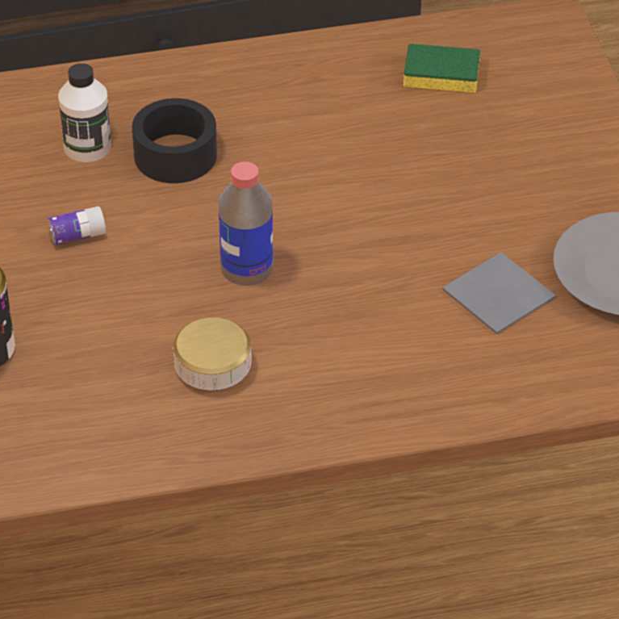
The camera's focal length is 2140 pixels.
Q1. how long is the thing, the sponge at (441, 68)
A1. 0.09m

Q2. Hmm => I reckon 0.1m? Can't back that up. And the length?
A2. 0.09m

